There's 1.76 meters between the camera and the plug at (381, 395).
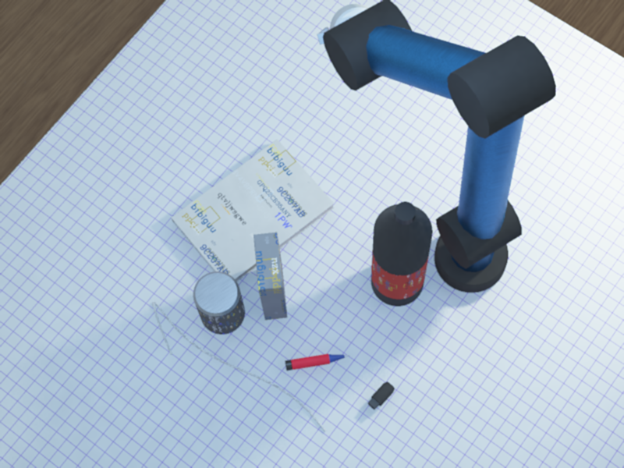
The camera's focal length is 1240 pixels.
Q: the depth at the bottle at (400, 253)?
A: approx. 1.63 meters
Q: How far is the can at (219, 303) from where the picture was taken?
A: approx. 1.73 meters
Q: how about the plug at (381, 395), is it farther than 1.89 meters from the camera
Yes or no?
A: no
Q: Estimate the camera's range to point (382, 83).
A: approx. 1.96 meters
